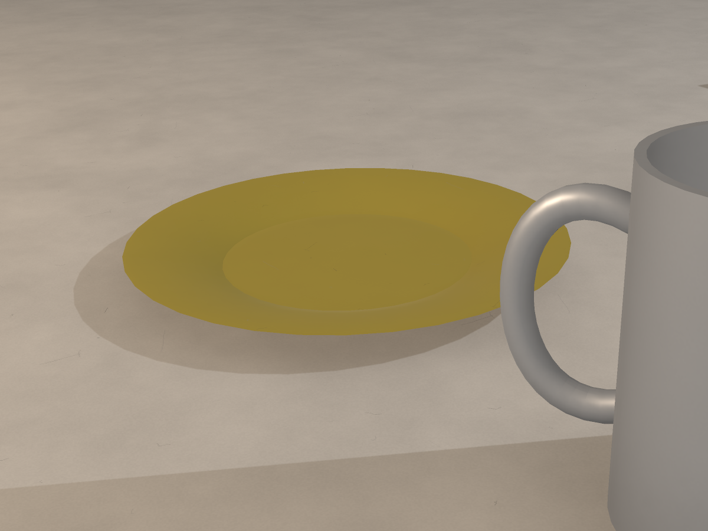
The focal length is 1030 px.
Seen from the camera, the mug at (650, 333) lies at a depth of 9.9 inches.
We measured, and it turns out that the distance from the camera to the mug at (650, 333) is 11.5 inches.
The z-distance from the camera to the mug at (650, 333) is 11.5 inches.
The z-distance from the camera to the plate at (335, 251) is 21.4 inches.
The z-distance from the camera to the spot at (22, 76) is 38.9 inches.
